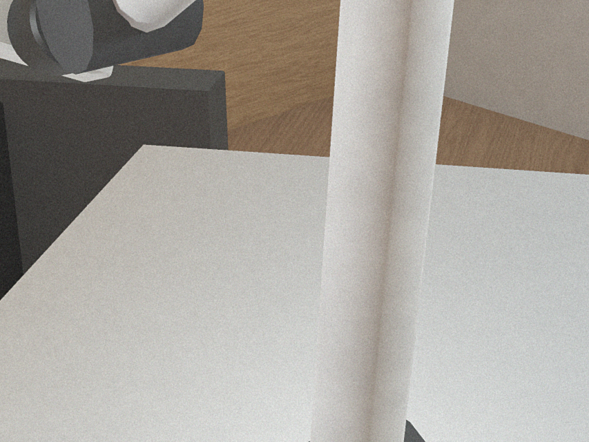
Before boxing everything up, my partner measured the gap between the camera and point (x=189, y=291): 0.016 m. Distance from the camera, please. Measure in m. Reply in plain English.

About 1.423 m, going by the photo. Is 0.016 m a typo?

